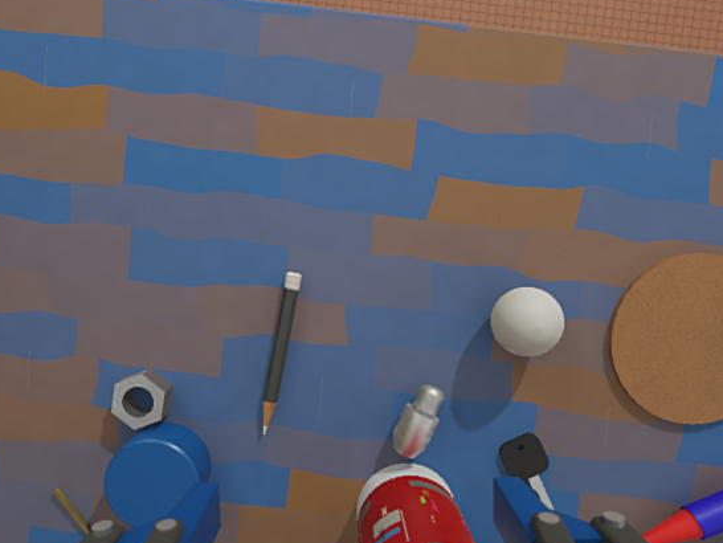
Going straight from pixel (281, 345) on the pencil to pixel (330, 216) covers 0.07 m.
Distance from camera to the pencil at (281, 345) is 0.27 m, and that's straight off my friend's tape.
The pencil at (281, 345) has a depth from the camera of 0.27 m.
